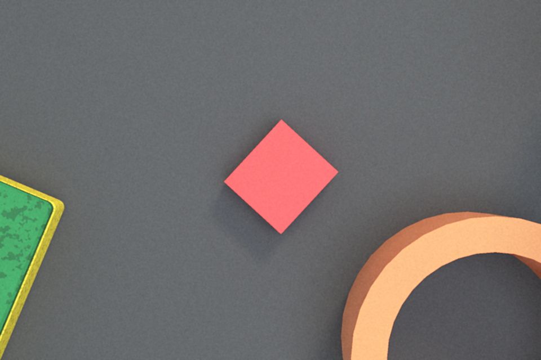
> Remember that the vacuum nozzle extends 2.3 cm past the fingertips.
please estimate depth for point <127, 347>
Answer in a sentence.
The distance between the lens and point <127, 347> is 38.3 cm.
